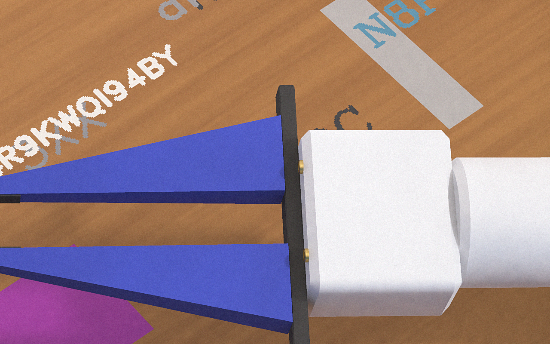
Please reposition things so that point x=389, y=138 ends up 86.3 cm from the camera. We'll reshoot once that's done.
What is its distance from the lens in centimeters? 87.1 cm
